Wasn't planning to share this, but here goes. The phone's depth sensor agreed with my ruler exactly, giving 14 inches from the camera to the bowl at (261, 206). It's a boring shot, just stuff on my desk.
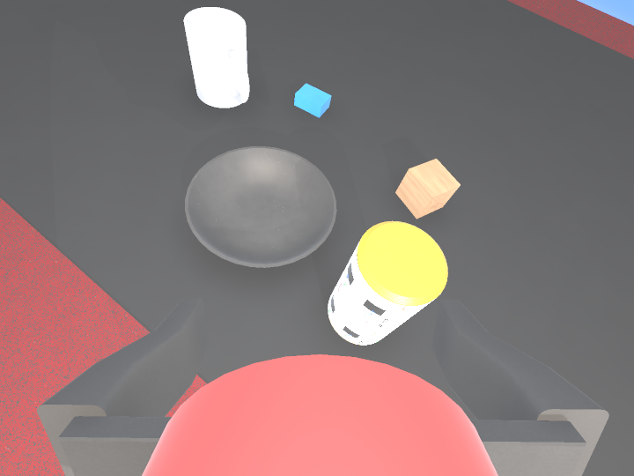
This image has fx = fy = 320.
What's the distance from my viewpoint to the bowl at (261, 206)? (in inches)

14 inches

